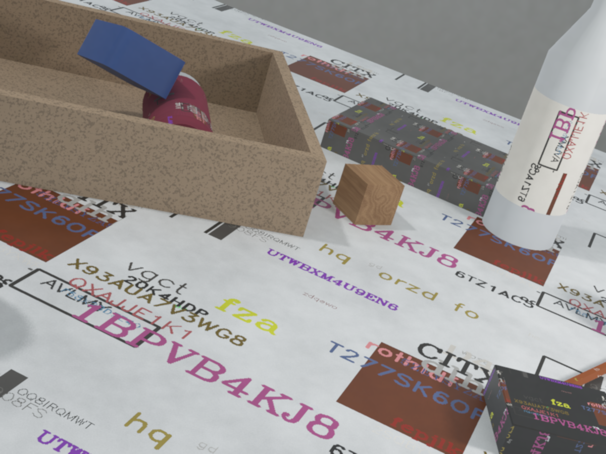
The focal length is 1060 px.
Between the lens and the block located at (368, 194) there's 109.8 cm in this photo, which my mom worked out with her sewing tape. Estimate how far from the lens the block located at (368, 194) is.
109.8 cm.
